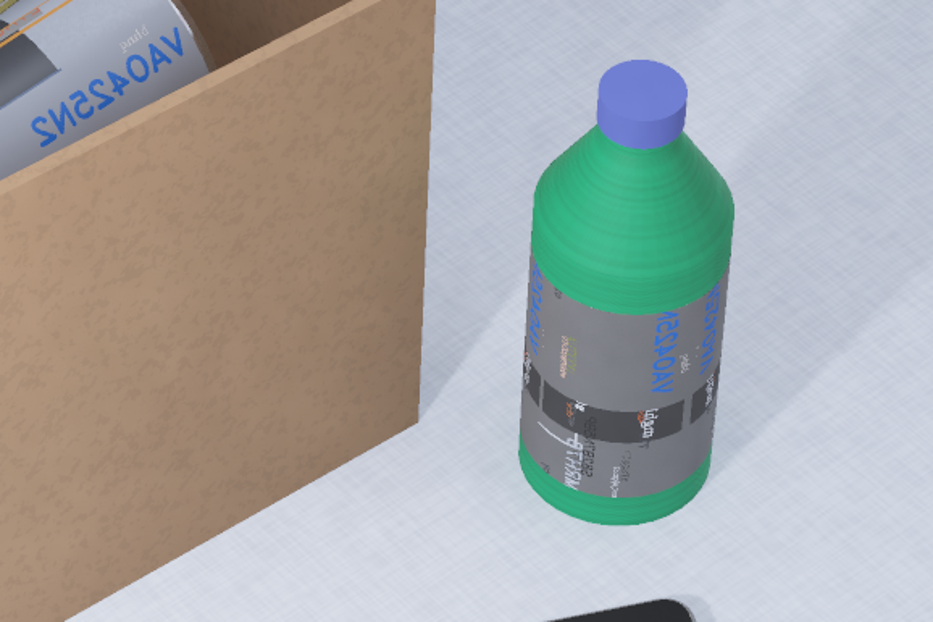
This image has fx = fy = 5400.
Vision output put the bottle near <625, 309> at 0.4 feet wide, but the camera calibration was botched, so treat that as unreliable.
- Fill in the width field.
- Approximately 0.2 feet.
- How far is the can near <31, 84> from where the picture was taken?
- Approximately 6 feet.
